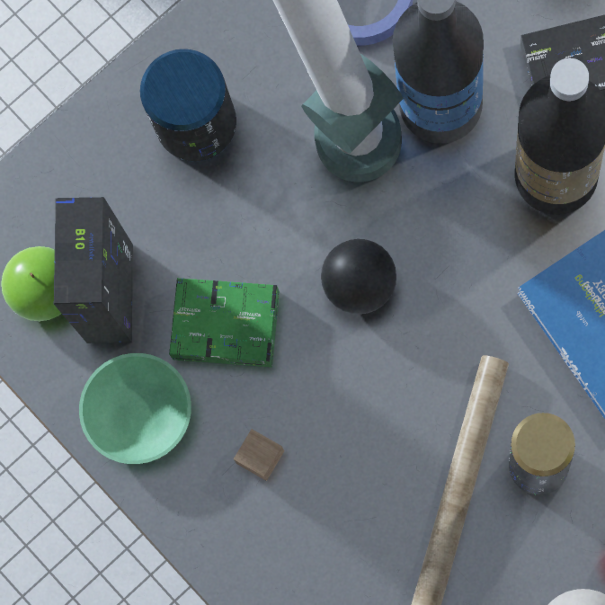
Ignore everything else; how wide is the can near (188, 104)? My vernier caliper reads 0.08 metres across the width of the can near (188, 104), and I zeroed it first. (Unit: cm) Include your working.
Real span = 8.0 cm (as stated)
So the width is 8.0 cm.
